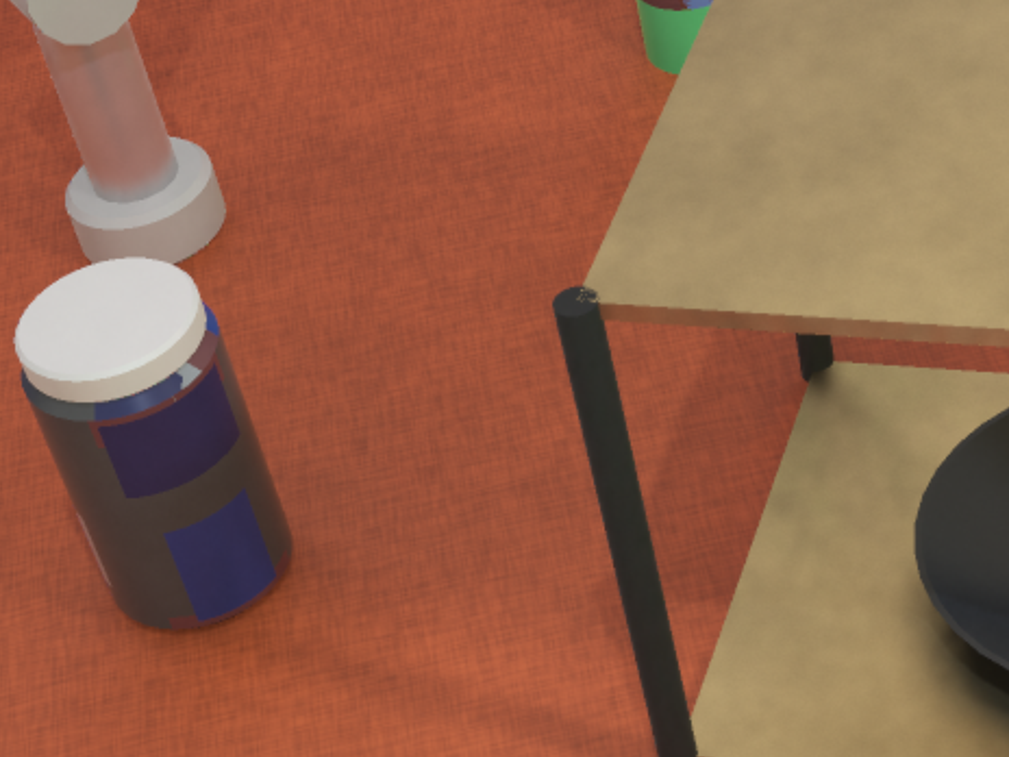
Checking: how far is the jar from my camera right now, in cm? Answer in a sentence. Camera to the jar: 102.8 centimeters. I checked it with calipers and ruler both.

The depth is 102.8 centimeters.

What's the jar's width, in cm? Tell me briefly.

8 centimeters

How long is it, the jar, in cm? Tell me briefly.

15.9 centimeters.

